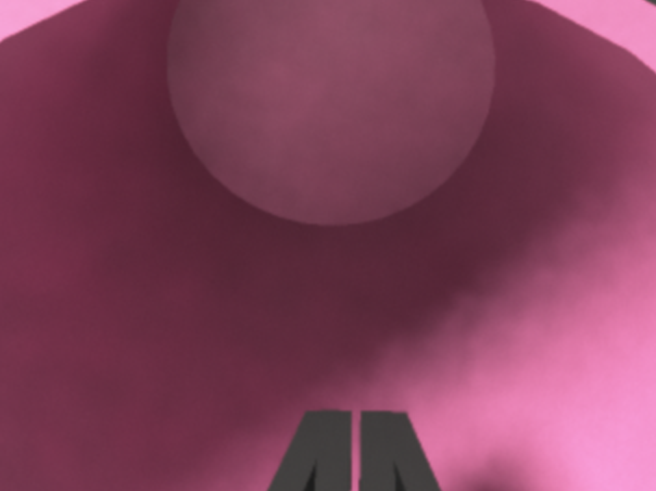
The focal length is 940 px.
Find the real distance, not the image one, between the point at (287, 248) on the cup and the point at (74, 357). 5.4 centimetres
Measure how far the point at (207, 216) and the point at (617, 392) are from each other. 7.7 centimetres
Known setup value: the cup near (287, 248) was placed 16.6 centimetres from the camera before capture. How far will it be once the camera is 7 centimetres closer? 9.6 centimetres
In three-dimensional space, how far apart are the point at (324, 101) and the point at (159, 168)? 3 centimetres
